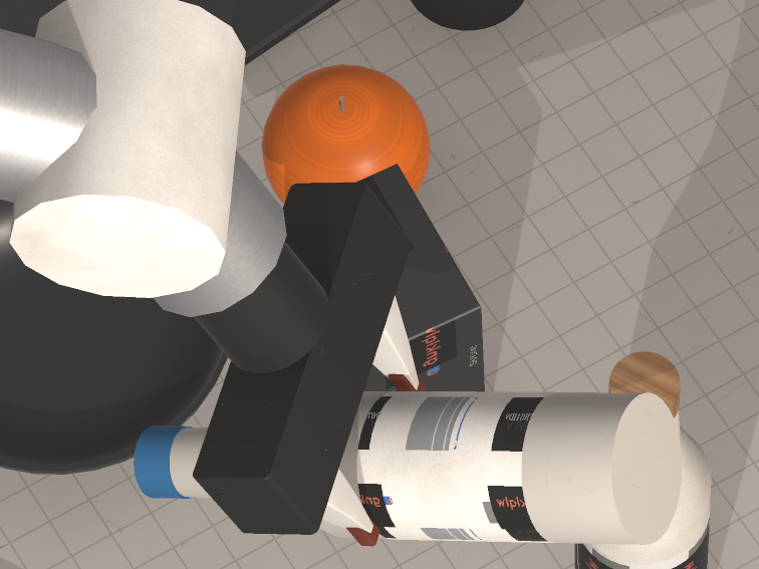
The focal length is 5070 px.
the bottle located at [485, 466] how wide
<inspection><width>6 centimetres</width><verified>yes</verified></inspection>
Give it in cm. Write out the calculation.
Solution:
Physical size = 6.0 cm (as stated)
So the width is 6.0 cm.
